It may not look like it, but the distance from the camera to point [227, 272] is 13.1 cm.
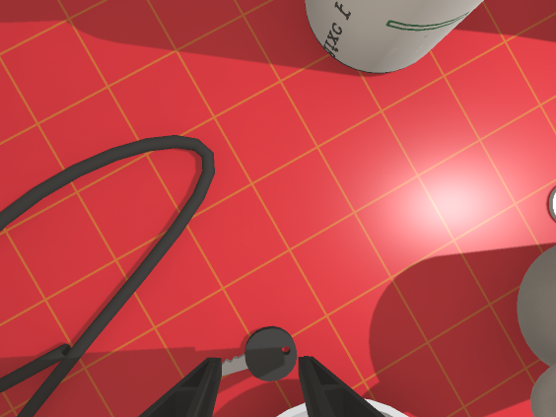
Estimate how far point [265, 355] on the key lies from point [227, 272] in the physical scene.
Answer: 4.1 cm
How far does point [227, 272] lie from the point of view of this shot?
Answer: 13.1 cm
